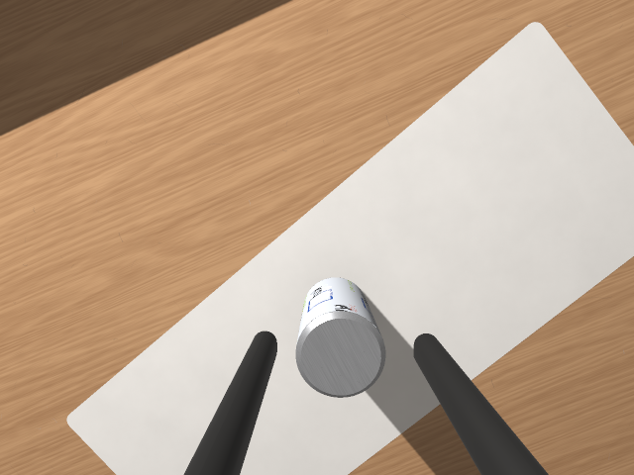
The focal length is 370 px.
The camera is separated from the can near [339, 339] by 26.7 cm.
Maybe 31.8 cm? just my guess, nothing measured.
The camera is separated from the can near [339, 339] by 26.7 cm.
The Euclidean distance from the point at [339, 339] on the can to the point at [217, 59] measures 28.9 cm.
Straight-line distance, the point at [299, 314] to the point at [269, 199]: 12.4 cm.
